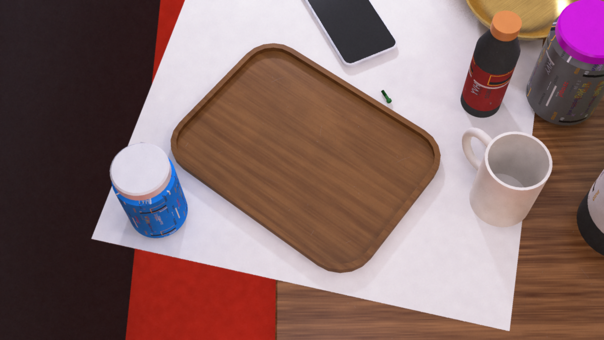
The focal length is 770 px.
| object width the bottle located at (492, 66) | 47 mm |
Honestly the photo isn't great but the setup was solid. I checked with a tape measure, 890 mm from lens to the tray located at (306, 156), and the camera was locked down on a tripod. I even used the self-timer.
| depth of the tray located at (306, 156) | 890 mm |
